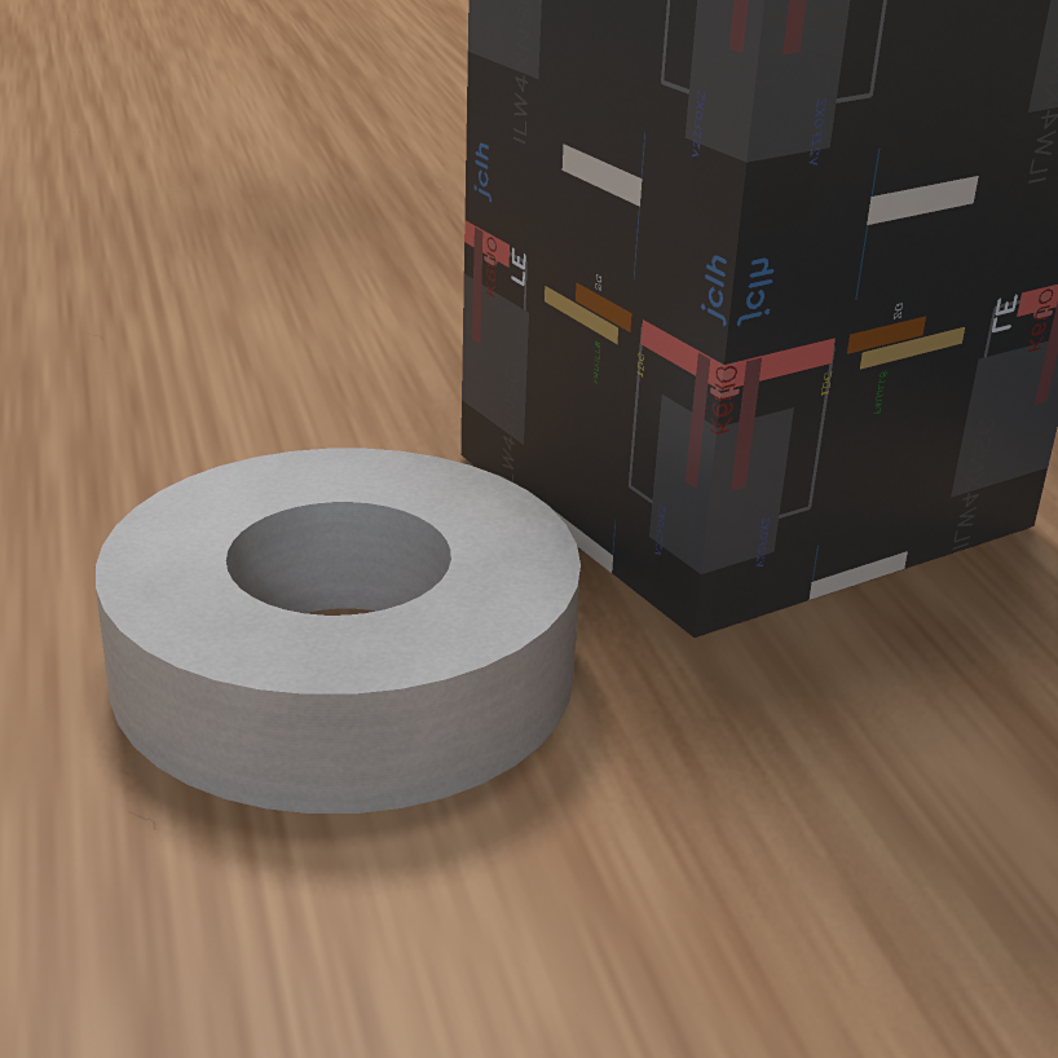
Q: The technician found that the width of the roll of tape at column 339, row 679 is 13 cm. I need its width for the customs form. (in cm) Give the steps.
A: Actual span = 13.0 cm (as stated)
There's nothing to calculate: the width is 13.0 cm.
